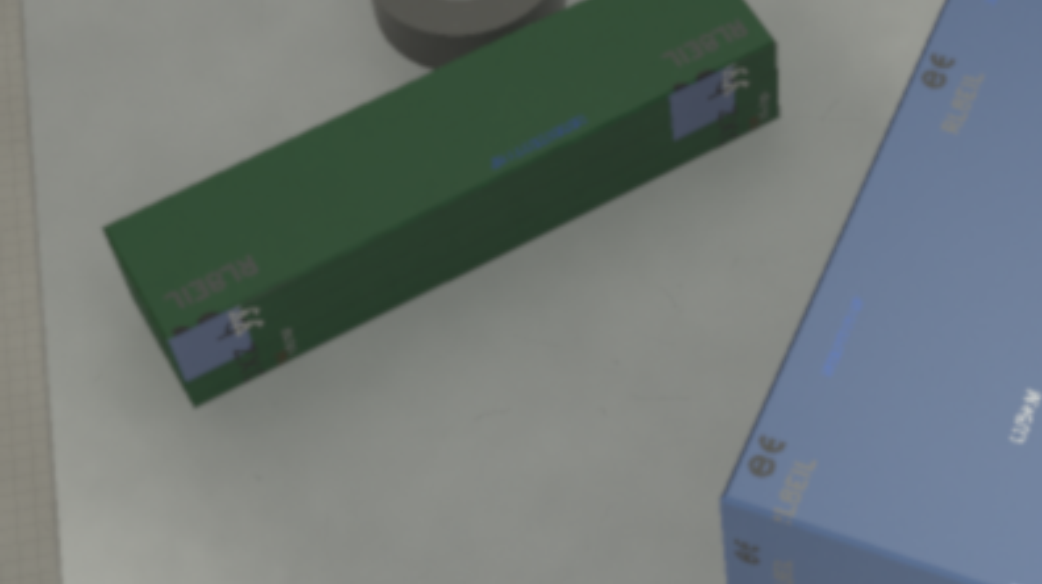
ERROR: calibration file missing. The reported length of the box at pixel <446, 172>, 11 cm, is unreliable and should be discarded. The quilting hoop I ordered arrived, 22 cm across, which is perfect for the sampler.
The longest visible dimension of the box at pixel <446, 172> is 19 cm.
